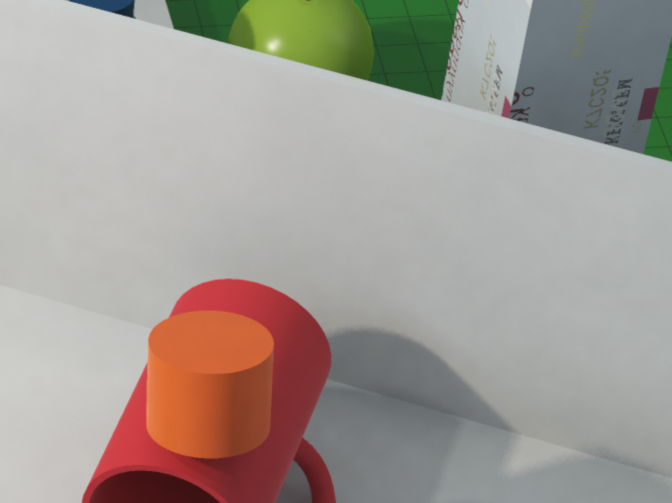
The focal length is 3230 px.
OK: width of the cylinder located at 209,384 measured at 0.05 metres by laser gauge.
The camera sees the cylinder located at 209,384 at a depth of 1.3 metres.
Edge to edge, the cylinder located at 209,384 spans 0.05 metres.
